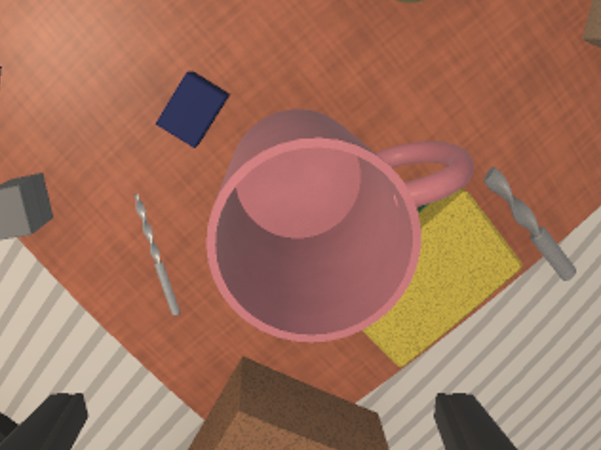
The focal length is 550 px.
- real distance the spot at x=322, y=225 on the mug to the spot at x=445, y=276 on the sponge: 2.8 in
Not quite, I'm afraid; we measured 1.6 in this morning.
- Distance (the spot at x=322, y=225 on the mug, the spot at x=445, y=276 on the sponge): 1.6 in
